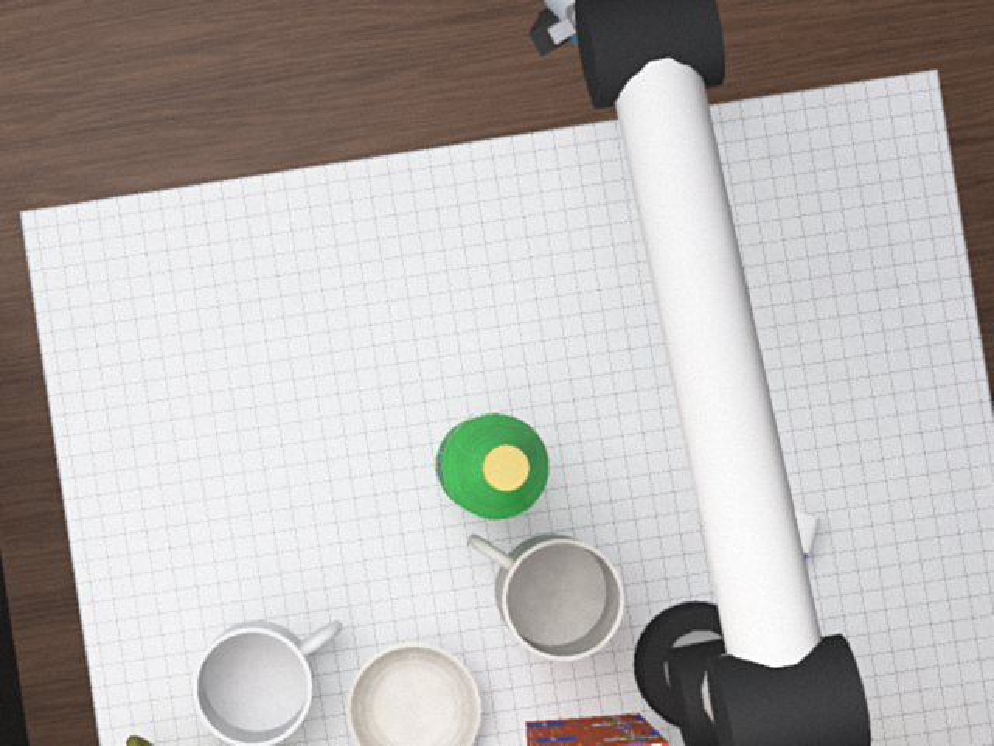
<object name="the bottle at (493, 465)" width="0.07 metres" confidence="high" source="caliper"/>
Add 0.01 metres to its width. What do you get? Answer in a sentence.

That comes to 0.08 metres.

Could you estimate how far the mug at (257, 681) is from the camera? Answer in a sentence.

That's 1.57 metres.

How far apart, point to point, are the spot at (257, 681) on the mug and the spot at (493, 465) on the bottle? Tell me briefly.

Straight line: 0.33 metres.

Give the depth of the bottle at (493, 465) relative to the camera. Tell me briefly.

1.31 metres from the camera.

